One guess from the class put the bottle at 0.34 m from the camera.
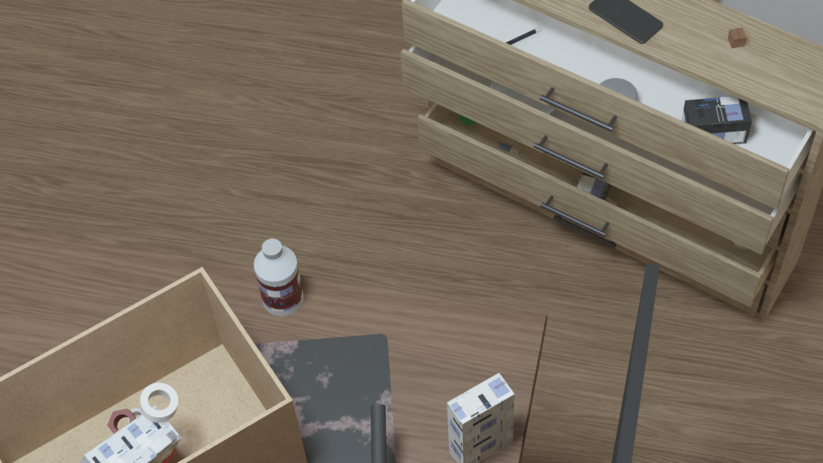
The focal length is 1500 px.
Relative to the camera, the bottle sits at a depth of 2.29 m.
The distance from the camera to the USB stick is 2.1 m.
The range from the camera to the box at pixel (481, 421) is 2.11 m.
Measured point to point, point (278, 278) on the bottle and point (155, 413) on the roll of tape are 0.3 m apart.
